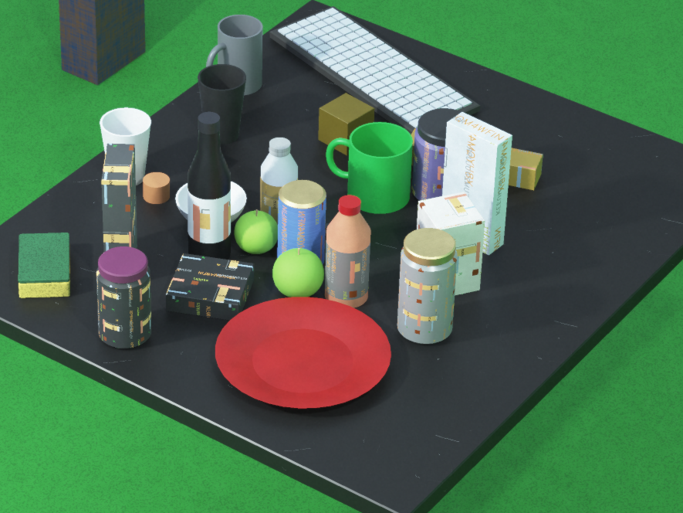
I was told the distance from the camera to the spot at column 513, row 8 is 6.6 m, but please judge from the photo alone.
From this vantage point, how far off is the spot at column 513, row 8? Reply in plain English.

Roughly 5.77 m from the viewpoint.

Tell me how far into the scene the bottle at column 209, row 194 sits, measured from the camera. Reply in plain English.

I'd estimate 3.62 m.

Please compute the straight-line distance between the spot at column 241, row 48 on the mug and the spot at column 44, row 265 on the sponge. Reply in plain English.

That's roughly 0.55 m.

